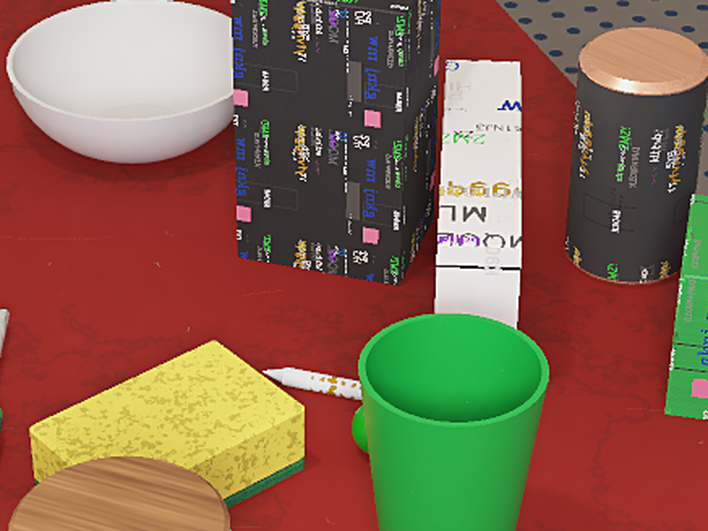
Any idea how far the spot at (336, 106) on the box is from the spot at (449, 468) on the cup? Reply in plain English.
Close to 268 mm.
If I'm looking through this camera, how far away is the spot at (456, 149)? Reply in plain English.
1121 mm.
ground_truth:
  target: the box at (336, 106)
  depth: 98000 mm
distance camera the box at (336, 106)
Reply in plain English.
That 98000 mm doesn't fit this picture. I'd estimate 1123 mm.
